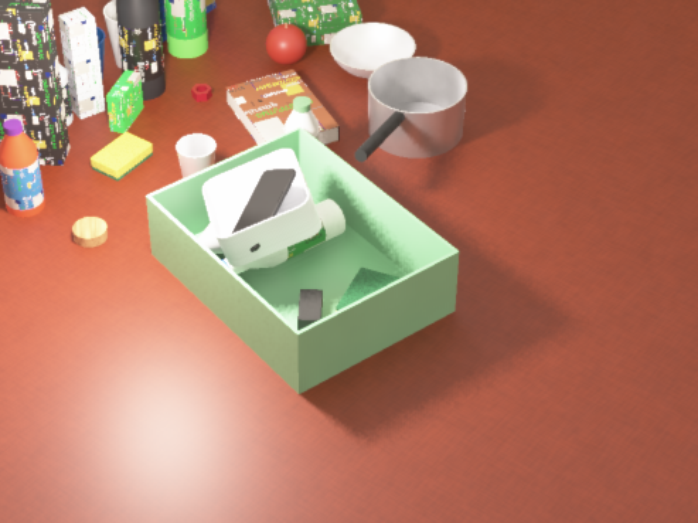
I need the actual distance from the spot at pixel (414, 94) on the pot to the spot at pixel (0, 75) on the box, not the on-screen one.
I'd say 2.4 ft.
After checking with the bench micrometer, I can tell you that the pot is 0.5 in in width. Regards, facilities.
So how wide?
It looks closer to 0.5 ft, so I'd double-check that 0.5 in.
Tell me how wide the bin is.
I'd say 0.5 ft.
